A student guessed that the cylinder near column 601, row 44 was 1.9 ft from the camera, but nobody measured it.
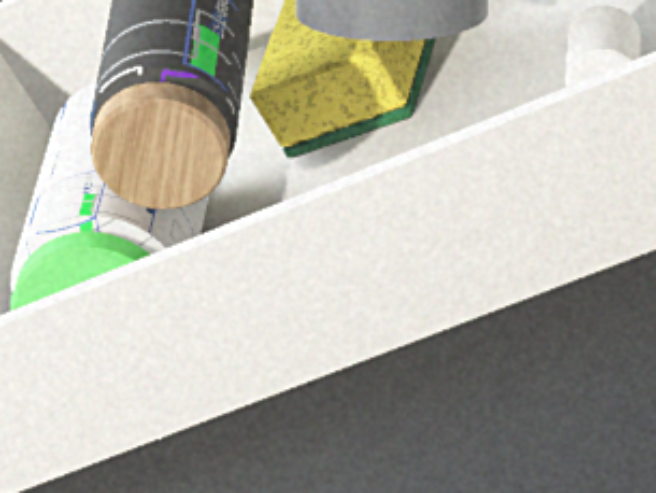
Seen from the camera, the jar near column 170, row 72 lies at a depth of 4.4 ft.
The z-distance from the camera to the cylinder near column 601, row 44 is 4.4 ft.
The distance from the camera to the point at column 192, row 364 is 4.3 ft.
